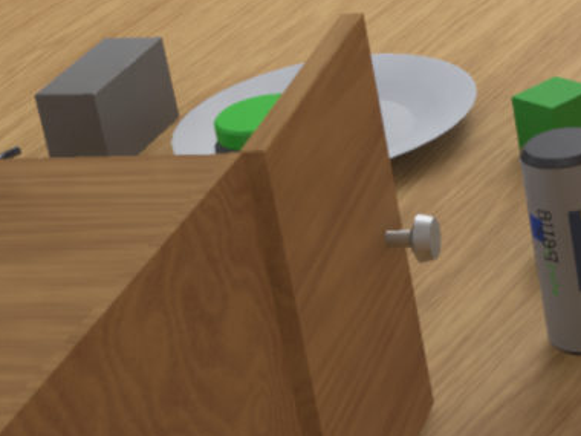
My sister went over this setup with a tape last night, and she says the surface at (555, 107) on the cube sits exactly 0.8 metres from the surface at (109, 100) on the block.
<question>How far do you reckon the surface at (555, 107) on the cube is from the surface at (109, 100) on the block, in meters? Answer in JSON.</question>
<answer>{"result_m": 0.8}</answer>
